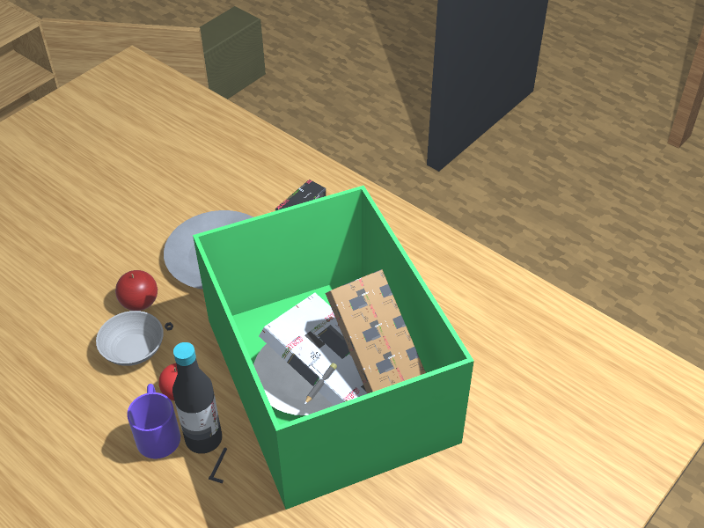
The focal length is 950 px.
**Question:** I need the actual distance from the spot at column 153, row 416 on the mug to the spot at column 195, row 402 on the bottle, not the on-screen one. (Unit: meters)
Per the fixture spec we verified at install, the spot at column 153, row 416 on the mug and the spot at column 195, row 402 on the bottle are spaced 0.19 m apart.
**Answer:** 0.19 m

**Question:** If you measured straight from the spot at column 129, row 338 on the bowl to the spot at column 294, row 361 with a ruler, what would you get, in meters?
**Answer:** 0.4 m

